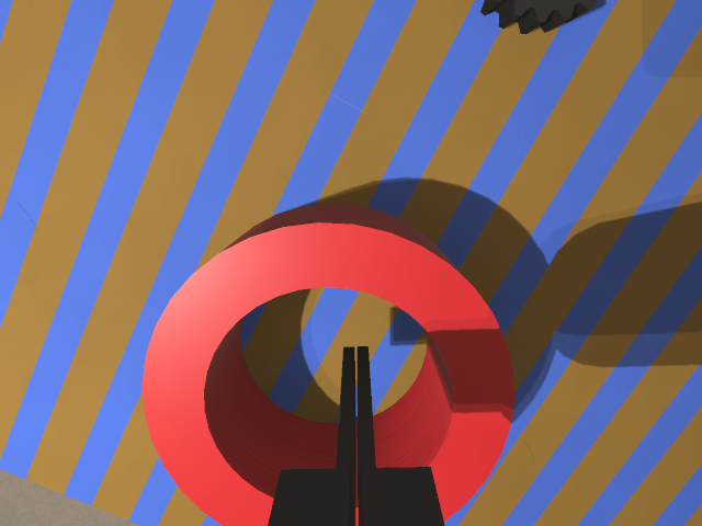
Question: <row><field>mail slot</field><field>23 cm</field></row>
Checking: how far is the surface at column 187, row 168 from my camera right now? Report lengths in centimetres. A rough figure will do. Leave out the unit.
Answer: 17

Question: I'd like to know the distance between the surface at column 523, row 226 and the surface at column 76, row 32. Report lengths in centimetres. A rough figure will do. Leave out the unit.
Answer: 18

